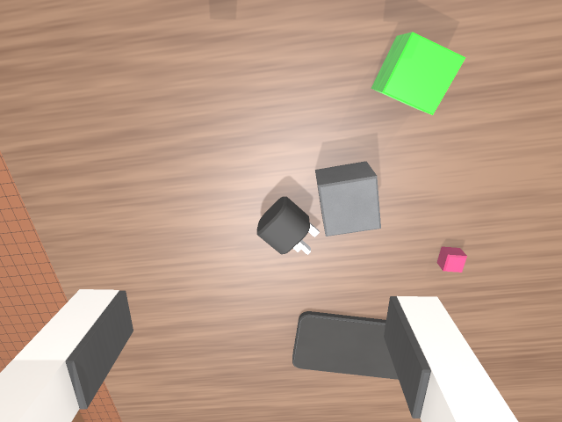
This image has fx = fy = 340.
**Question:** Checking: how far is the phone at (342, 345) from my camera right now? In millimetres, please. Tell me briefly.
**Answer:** 366 mm or so.

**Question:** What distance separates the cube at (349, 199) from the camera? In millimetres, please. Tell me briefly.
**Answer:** 262 mm from the camera.

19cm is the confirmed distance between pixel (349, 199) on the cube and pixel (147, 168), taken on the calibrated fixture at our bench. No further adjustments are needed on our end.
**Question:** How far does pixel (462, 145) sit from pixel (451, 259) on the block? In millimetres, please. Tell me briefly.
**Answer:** It comes to 108 mm.

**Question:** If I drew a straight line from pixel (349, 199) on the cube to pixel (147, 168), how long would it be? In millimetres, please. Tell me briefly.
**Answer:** I get 190 mm.

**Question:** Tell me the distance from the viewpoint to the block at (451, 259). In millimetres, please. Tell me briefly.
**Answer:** The camera is 333 mm from the block at (451, 259).

